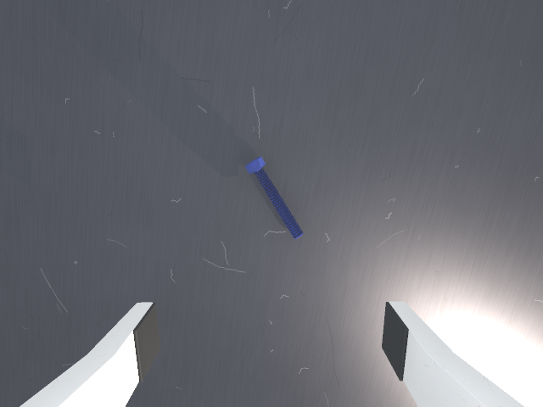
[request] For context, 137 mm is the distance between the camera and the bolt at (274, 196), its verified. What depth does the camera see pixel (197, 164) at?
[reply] 140 mm
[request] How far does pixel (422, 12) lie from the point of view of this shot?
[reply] 130 mm
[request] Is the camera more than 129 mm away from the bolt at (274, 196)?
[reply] yes
